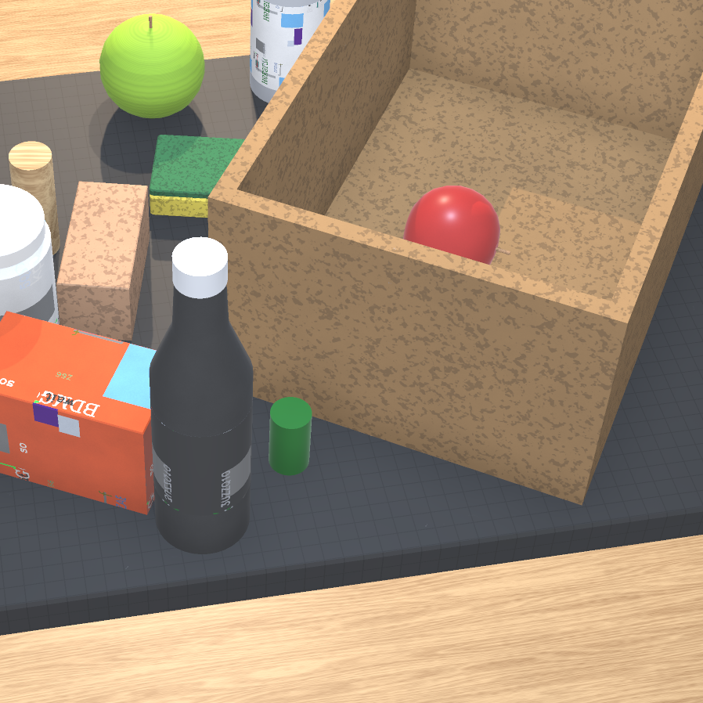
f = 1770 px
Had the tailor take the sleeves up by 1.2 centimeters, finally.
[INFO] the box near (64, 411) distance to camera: 107 centimeters.
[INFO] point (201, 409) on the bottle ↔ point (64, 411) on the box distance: 11 centimeters.
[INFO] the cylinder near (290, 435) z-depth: 112 centimeters.
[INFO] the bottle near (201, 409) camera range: 100 centimeters.
